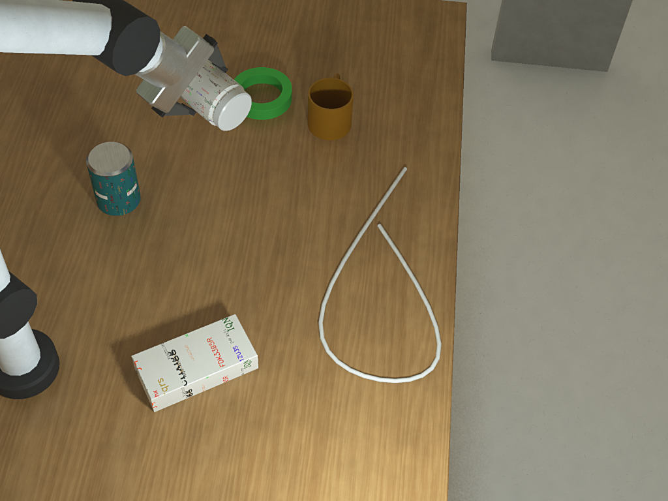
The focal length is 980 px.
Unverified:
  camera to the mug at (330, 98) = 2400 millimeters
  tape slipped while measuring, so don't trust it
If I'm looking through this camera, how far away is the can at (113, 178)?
1560 millimeters
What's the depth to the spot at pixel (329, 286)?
1566 millimeters
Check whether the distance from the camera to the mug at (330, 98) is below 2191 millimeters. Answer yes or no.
yes
